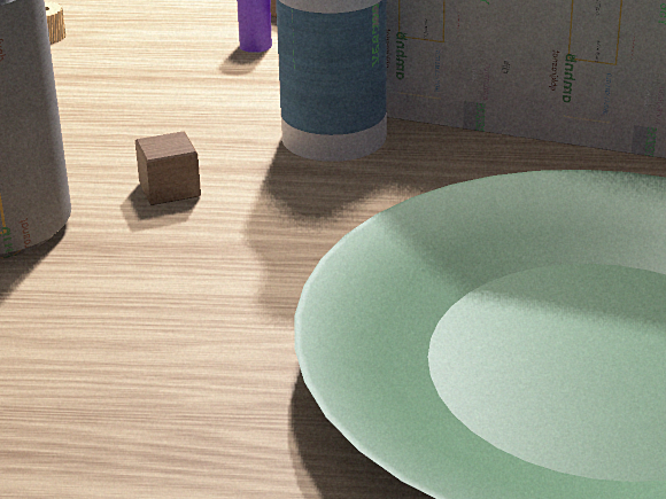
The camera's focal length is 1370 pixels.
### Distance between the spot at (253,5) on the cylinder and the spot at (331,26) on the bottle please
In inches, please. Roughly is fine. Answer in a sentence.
Going straight from the spot at (253,5) on the cylinder to the spot at (331,26) on the bottle covers 6 inches.

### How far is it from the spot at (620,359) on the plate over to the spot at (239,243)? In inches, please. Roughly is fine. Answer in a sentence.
Taking depth into account, the spot at (620,359) on the plate and the spot at (239,243) are 7 inches apart.

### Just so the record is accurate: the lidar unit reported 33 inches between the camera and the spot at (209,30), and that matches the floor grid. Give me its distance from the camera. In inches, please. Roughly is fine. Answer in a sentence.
The depth of the spot at (209,30) is 33 inches.

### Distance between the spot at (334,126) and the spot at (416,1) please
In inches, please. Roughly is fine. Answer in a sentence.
Between the spot at (334,126) and the spot at (416,1), the distance is 3 inches.

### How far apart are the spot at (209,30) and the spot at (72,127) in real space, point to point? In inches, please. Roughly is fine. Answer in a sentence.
The Euclidean distance from the spot at (209,30) to the spot at (72,127) measures 6 inches.

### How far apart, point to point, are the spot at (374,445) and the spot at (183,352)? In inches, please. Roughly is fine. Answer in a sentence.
As the crow flies, the spot at (374,445) to the spot at (183,352) is 5 inches.

